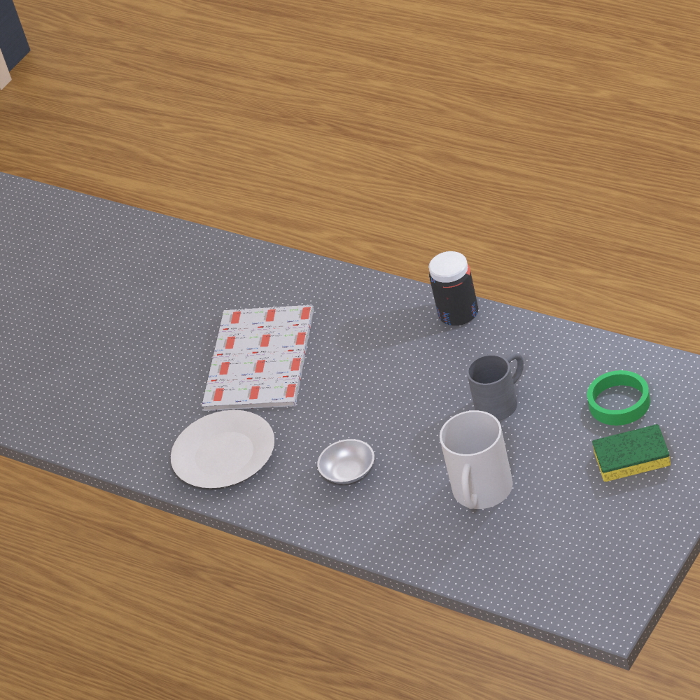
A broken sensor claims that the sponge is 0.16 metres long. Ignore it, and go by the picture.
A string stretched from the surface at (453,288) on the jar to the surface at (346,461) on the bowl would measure 0.33 metres.
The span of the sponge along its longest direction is 0.1 metres.
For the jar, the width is 0.07 metres.
